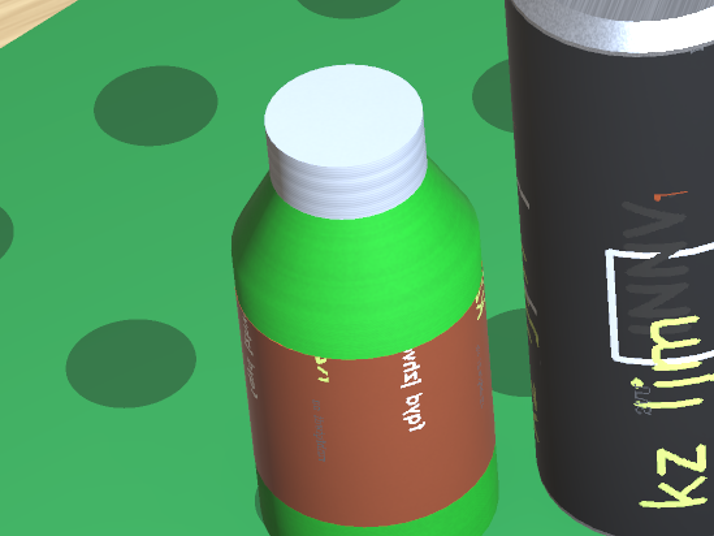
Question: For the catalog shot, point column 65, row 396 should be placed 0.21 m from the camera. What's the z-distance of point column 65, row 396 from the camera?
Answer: About 1.183 m

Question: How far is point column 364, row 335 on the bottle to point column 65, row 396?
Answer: About 0.11 m

